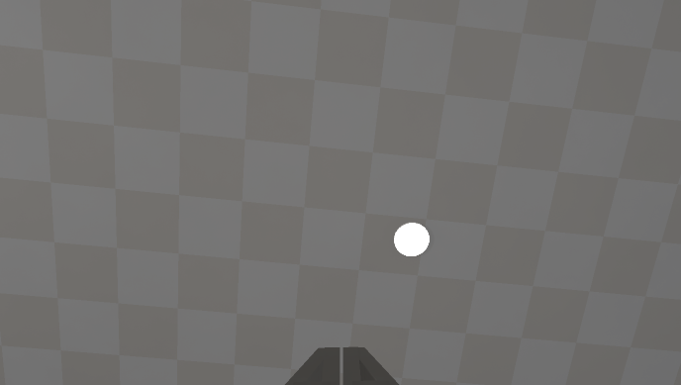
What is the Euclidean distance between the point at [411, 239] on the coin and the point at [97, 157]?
21 centimetres.
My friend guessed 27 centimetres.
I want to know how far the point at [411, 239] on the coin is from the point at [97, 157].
21 centimetres.
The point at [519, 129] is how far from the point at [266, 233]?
18 centimetres.
